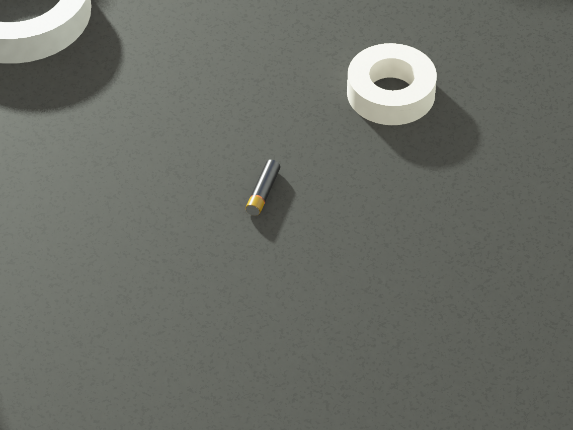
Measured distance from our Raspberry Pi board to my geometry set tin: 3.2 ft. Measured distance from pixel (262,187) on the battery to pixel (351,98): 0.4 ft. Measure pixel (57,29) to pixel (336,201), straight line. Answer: About 0.9 ft.
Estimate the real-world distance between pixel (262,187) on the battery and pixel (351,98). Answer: 0.4 ft.
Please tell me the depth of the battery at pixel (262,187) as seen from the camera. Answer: About 5.7 ft.
